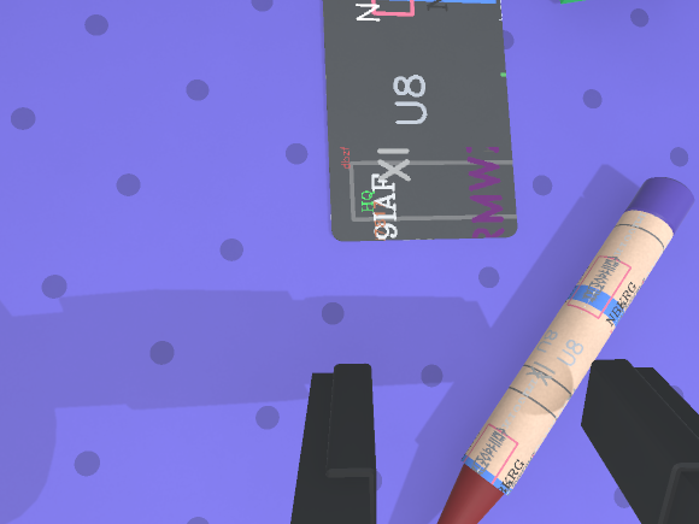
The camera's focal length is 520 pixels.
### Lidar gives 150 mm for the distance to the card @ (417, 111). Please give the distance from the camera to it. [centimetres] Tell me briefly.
The depth of the card @ (417, 111) is 15 centimetres.

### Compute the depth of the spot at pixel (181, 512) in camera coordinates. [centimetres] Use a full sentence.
Along the camera's viewing axis, the spot at pixel (181, 512) is 13.2 centimetres out.

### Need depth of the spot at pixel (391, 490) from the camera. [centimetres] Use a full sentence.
The distance from the camera to the spot at pixel (391, 490) is 13.7 centimetres.

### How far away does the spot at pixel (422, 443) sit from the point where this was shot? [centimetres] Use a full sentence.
The camera depth at the spot at pixel (422, 443) is 13.9 centimetres.

